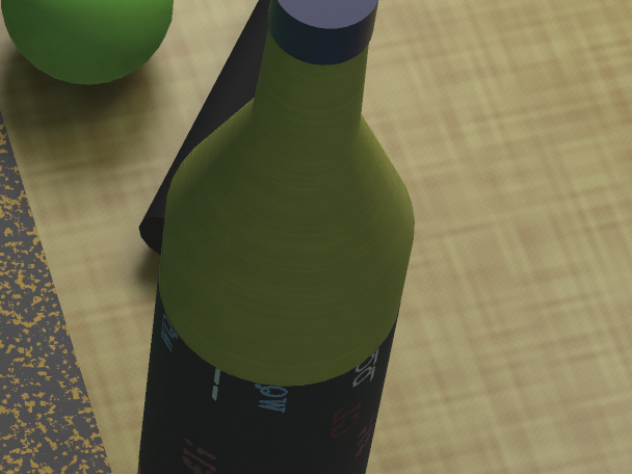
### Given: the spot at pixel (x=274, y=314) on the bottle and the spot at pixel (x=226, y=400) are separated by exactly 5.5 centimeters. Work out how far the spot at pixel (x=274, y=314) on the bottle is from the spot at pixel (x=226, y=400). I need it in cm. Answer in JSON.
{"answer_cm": 5.5}

